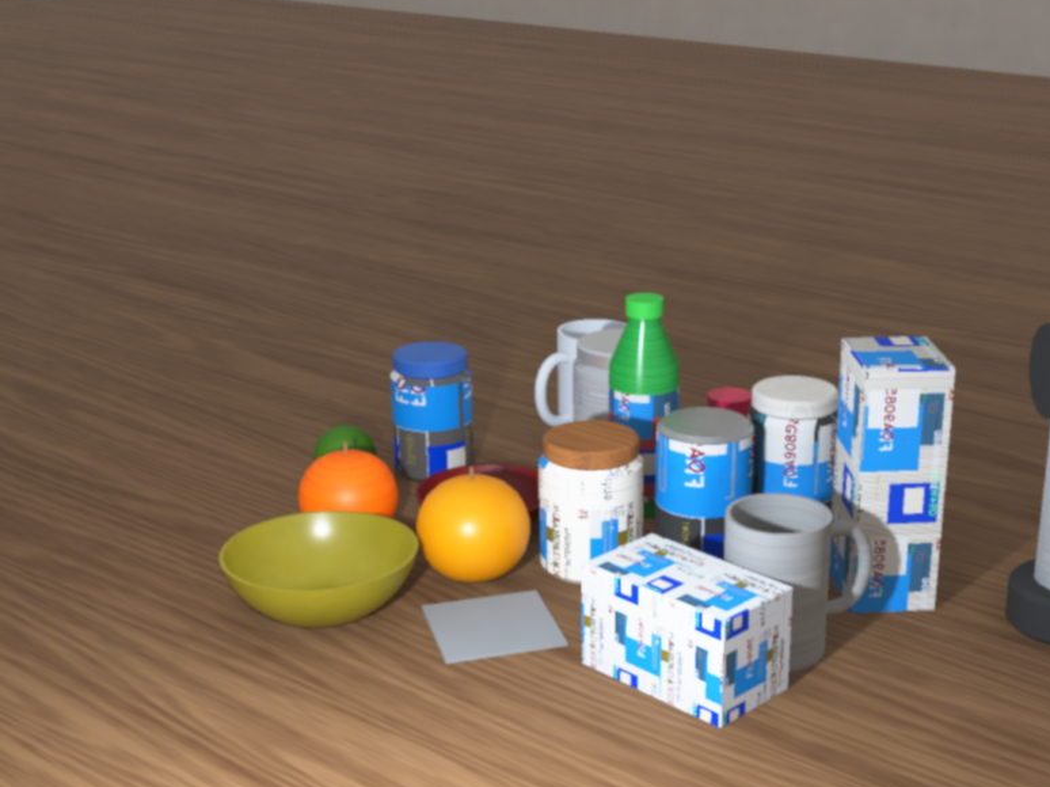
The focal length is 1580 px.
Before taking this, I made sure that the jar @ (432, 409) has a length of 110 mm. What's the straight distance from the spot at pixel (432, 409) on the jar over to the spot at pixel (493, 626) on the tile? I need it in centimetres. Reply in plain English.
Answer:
The segment joining the spot at pixel (432, 409) on the jar and the spot at pixel (493, 626) on the tile has a length of 27.9 cm.
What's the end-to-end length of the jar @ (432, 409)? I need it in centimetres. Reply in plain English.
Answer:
The overall length of the jar @ (432, 409) works out to 11 cm.
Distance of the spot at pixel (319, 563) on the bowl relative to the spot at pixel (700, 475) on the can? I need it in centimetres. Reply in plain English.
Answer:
In the real scene, the spot at pixel (700, 475) on the can and the spot at pixel (319, 563) on the bowl are separated by 28.8 cm, point to point.
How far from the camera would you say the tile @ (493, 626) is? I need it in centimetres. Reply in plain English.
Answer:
The depth of the tile @ (493, 626) is 109.8 cm.
